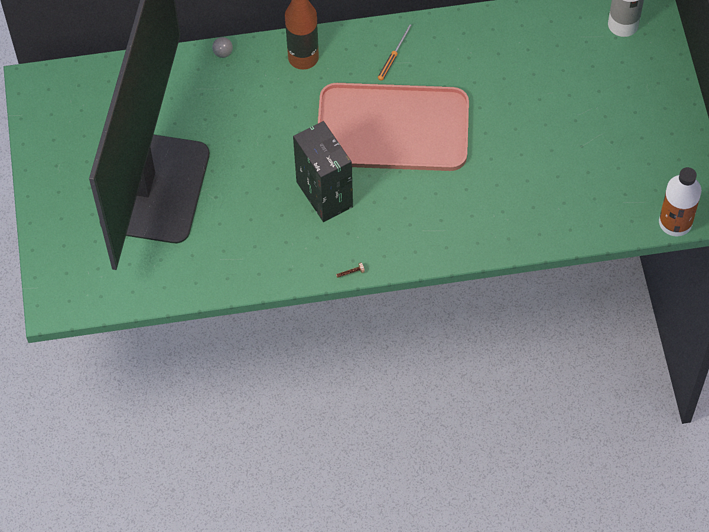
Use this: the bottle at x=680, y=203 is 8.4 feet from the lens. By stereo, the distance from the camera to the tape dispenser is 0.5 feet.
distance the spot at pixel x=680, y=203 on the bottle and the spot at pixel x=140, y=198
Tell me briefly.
It comes to 2.3 feet.
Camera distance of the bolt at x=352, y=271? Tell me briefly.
The camera is 8.6 feet from the bolt at x=352, y=271.
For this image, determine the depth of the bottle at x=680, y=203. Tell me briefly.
It's 8.4 feet.
